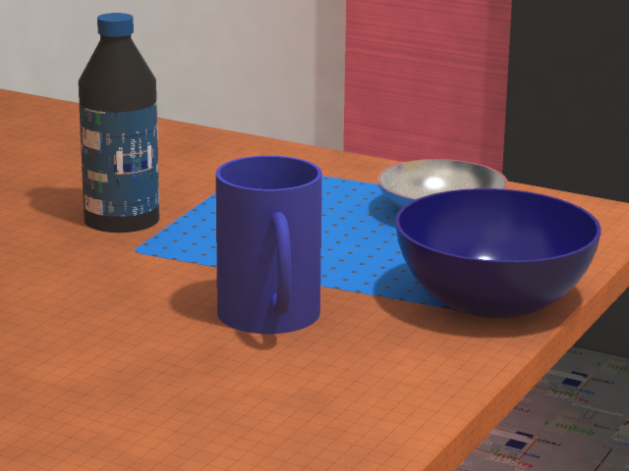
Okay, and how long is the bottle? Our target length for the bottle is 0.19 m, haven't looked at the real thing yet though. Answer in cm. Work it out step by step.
Distance ≈ 142.9 cm
Endpoints: (115, 13), (121, 231)
Apparent size = sqrt((121 - 115)^2 + (231 - 13)^2) = 218 px
Focal length ≈ 1680 px
Real size = distance * apparent size / focal length = 142.9 * 218 / 1680 = 18.5 cm
